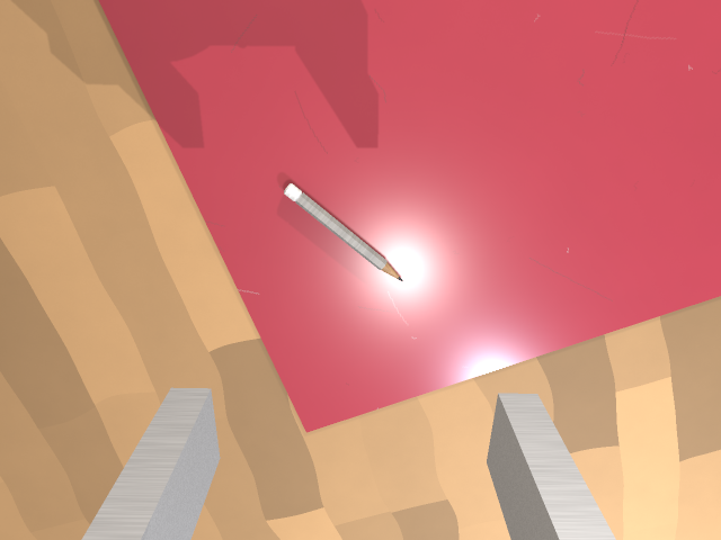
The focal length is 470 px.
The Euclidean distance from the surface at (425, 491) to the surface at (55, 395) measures 263 mm.
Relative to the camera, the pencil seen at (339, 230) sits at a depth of 272 mm.
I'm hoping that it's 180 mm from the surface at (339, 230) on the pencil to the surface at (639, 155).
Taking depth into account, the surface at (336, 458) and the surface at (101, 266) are 200 mm apart.
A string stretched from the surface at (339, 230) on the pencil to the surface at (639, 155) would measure 178 mm.
